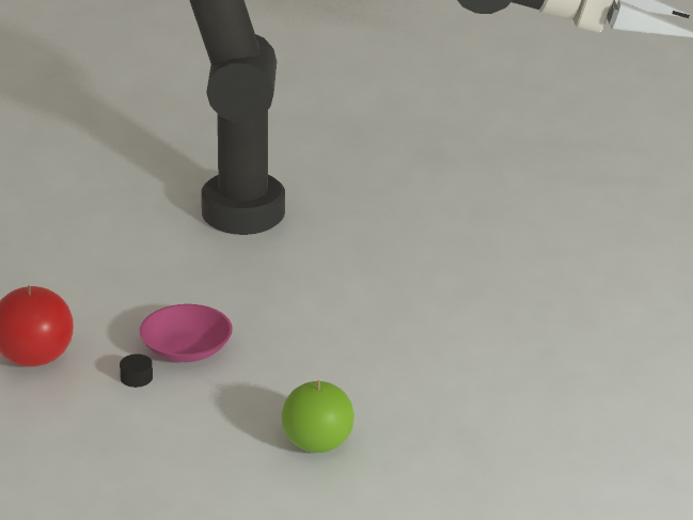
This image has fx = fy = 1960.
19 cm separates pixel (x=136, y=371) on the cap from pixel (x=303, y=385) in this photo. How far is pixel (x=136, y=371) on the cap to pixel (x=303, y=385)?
From what you told me, 19 cm.
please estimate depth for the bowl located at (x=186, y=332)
Depth: 203 cm.
